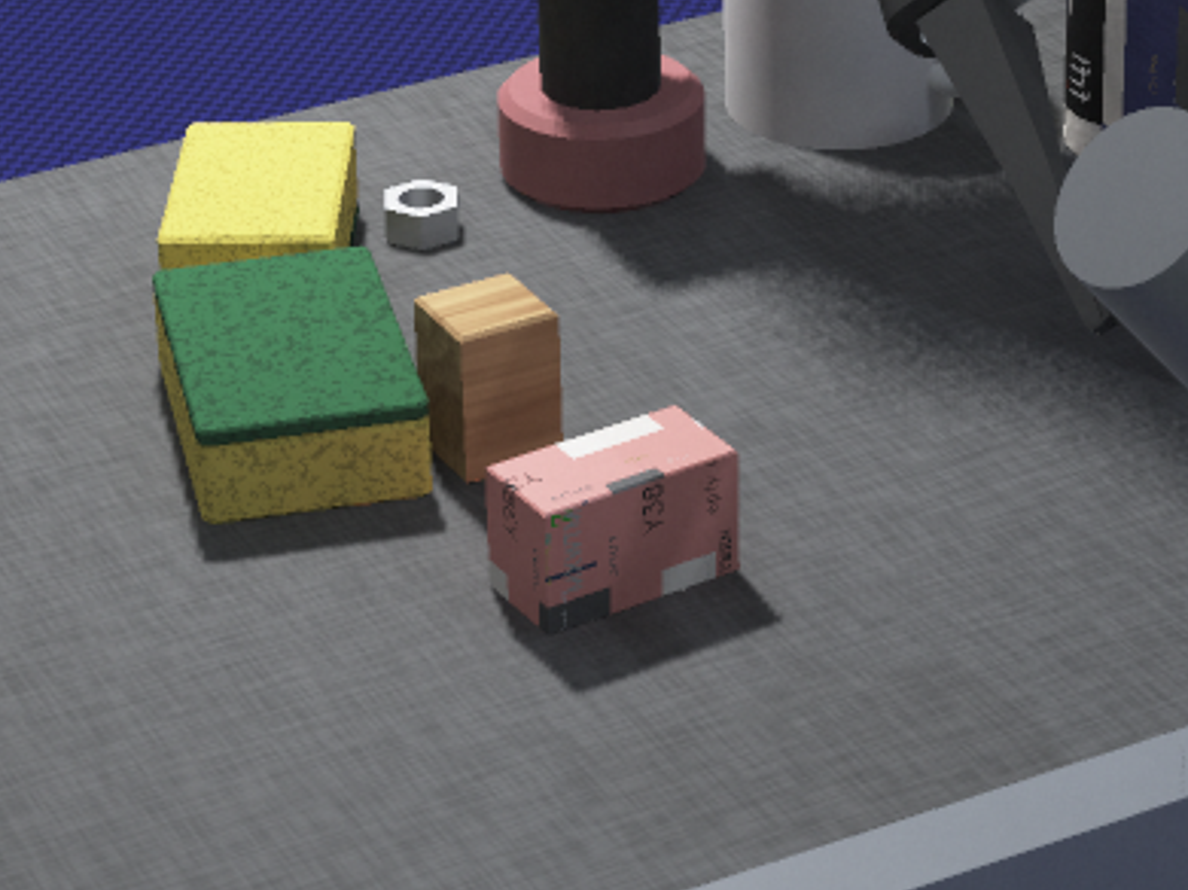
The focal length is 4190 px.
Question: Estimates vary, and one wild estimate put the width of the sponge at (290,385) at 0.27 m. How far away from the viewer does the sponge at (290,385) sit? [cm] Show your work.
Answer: Real size ≈ 7.7 cm
Edges: (170, 399), (412, 368)
Apparent size = √((412 - 170)² + (399 - 368)²) = 244 px
Distance from the camera = focal length × real size / apparent size = 4190 × 7.7 / 244 = 132.2 cm
